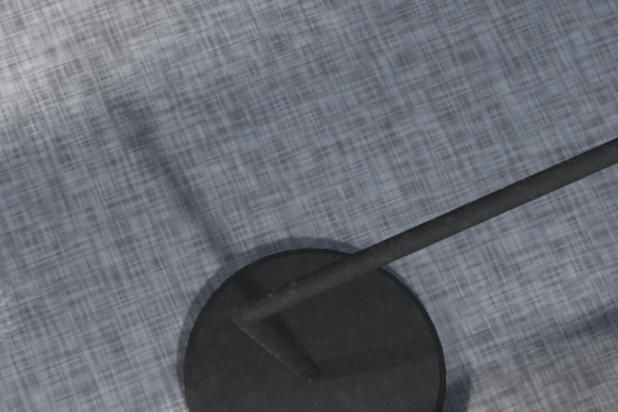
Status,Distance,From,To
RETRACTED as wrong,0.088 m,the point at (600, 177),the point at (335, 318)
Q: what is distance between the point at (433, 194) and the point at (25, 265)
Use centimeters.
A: Taking depth into account, the point at (433, 194) and the point at (25, 265) are 26.8 cm apart.
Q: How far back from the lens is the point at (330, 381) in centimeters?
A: The camera is separated from the point at (330, 381) by 109.2 cm.
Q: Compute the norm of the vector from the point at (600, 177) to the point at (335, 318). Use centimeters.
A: The distance from the point at (600, 177) to the point at (335, 318) is 20.6 cm.
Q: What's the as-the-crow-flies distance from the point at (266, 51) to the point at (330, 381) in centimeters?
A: Straight-line distance, the point at (266, 51) to the point at (330, 381): 23.3 cm.
